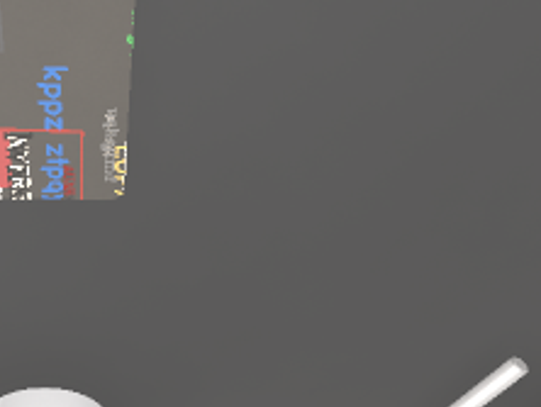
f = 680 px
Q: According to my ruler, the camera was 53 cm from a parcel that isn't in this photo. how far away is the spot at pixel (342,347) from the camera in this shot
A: I'd estimate 20.4 cm.
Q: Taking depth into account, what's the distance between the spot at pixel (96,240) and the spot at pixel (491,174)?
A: Close to 9.3 cm.
